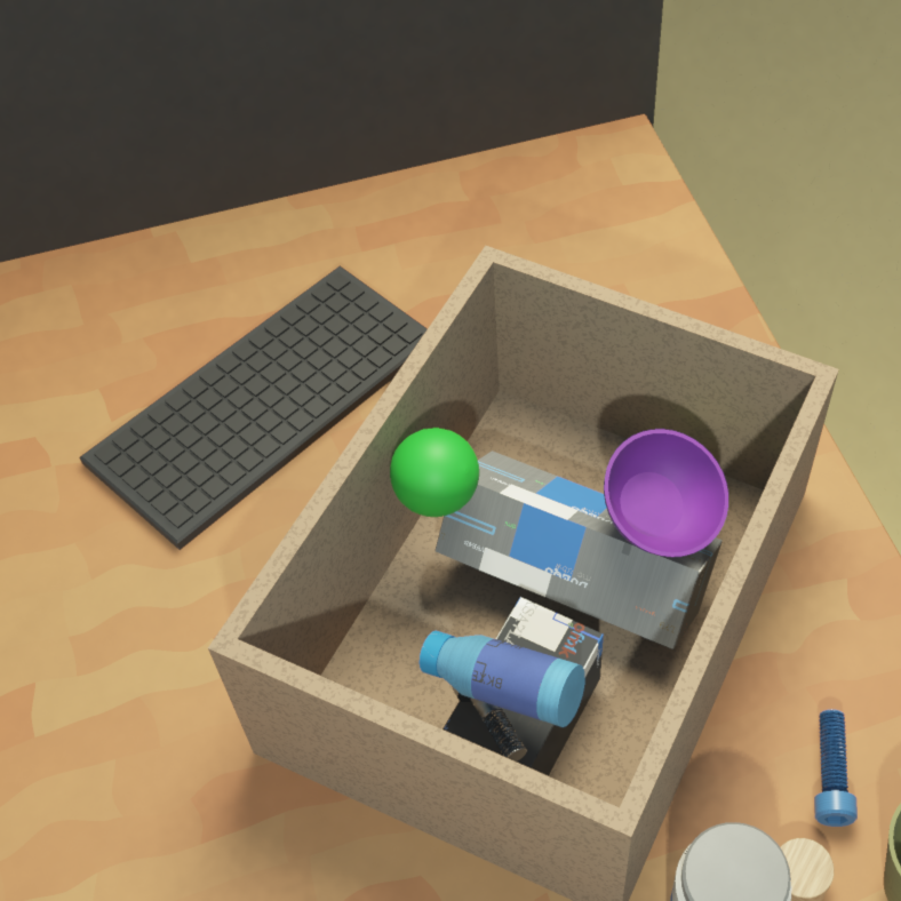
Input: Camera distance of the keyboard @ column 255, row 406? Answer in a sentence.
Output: The depth at the keyboard @ column 255, row 406 is 1197 mm.
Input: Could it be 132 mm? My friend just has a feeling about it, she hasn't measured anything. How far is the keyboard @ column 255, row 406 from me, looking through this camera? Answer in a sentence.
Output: The distance from the camera to the keyboard @ column 255, row 406 is 1197 mm.
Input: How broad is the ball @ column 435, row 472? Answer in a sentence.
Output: The ball @ column 435, row 472 measures 64 mm across.
